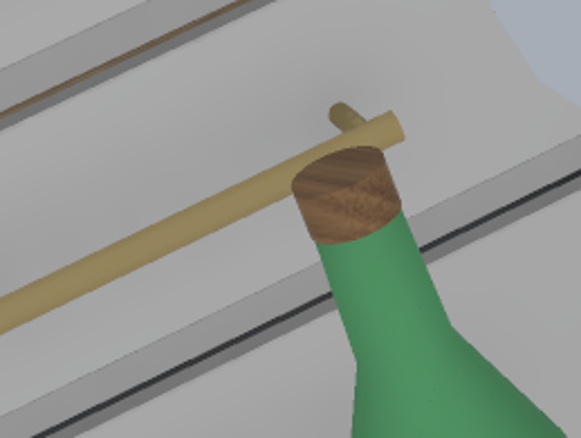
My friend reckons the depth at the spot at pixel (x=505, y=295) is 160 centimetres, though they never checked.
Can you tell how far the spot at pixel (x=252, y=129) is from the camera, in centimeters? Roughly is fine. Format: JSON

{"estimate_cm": 106}

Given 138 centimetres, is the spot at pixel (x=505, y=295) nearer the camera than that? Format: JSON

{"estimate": true}

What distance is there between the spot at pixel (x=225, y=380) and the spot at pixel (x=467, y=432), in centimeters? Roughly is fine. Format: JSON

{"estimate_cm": 12}

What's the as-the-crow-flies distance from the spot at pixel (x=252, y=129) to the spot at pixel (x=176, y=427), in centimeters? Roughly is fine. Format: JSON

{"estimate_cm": 11}

